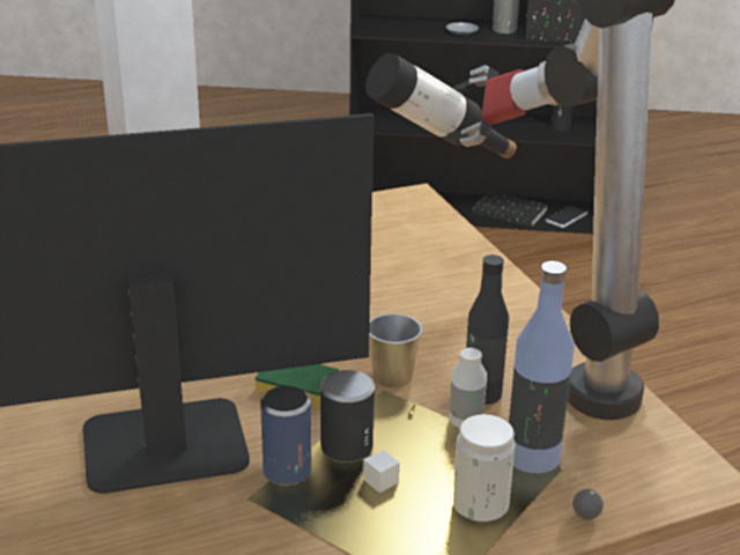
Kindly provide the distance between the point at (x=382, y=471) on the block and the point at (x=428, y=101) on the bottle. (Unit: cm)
60 centimeters
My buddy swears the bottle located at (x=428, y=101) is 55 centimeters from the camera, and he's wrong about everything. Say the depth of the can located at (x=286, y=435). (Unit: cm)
142 centimeters
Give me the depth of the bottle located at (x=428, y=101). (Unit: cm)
171 centimeters
